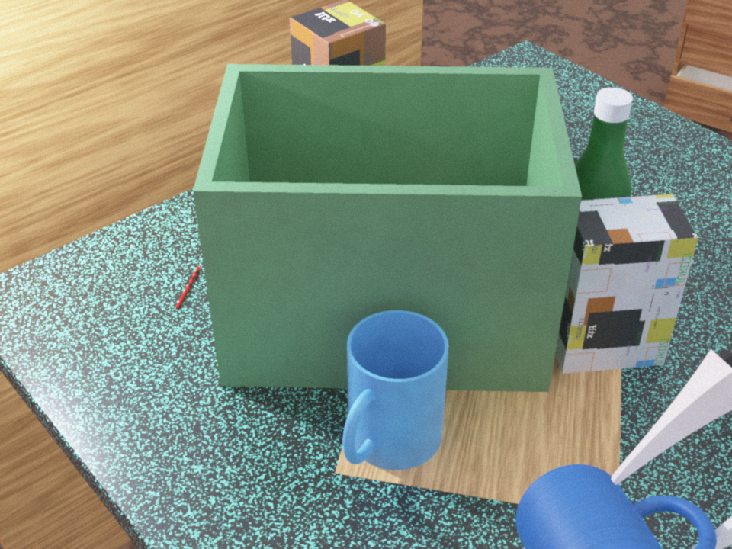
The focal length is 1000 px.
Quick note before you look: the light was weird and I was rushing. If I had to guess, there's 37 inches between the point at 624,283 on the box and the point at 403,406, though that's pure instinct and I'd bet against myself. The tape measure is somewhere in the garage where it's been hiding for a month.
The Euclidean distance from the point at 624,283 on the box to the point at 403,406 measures 8.9 inches.
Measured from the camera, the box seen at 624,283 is 34 inches away.
